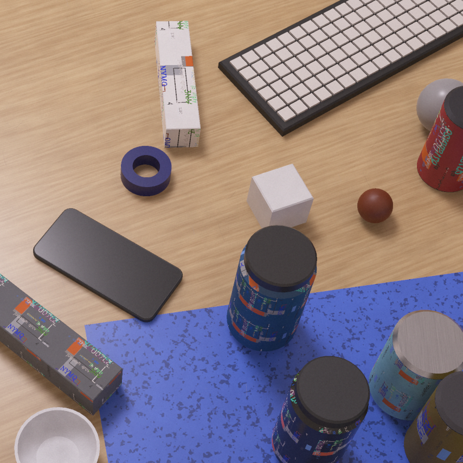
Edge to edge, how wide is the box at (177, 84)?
0.043m
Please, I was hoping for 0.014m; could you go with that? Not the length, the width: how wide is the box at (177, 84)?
0.043m
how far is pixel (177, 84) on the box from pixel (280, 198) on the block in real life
0.203m
